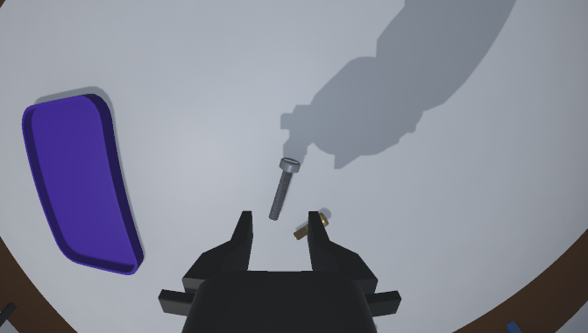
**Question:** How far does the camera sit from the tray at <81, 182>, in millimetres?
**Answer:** about 197 mm

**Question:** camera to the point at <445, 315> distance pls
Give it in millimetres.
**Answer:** about 289 mm

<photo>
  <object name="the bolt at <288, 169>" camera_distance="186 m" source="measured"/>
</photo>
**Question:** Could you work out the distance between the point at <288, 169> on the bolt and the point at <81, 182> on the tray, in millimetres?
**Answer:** about 205 mm

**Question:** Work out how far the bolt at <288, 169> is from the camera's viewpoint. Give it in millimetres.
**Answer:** That 186 m doesn't fit this picture. I'd estimate 186 mm.

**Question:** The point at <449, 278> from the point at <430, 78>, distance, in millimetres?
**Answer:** about 234 mm

